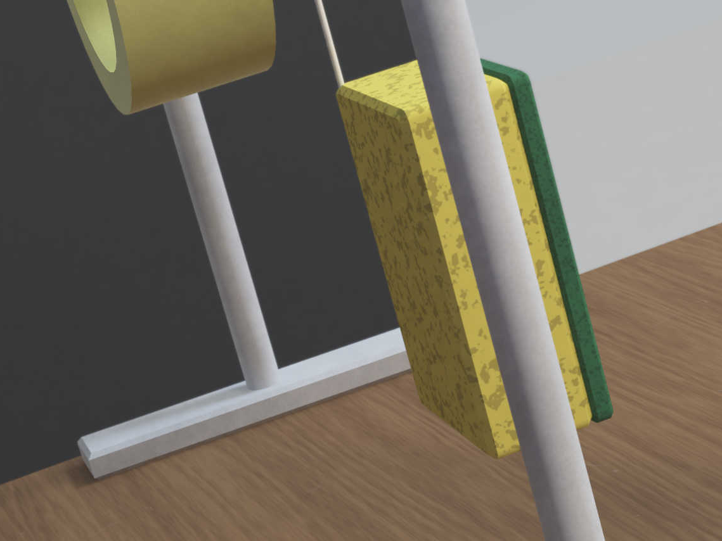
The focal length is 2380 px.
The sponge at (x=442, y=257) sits 63.1cm from the camera.
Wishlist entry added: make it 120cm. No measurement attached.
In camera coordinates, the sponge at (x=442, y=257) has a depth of 63.1cm.
